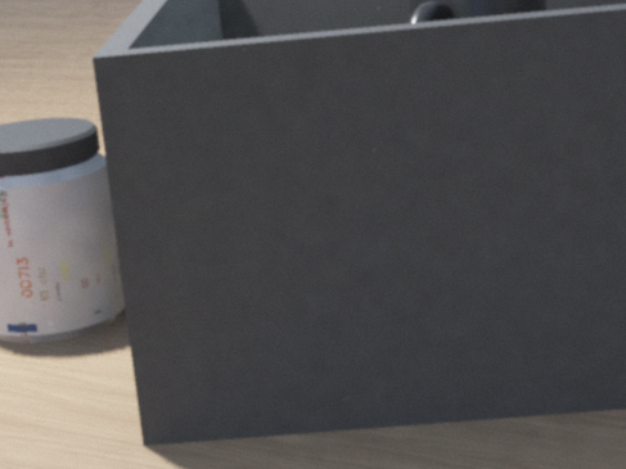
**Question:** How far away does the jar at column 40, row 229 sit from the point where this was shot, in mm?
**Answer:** 919 millimetres

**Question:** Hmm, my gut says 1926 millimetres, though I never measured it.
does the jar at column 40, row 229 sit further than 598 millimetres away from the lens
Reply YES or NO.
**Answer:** YES

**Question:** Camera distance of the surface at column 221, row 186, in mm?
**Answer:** 755 millimetres

